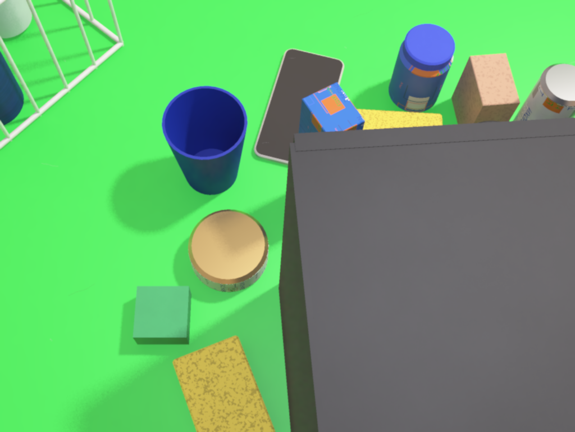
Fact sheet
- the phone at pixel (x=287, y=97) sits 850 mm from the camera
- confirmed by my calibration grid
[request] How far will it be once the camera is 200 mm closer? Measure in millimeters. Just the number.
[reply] 650
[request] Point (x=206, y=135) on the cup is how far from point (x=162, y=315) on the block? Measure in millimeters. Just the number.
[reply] 212
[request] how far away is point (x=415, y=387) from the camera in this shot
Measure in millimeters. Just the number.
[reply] 412
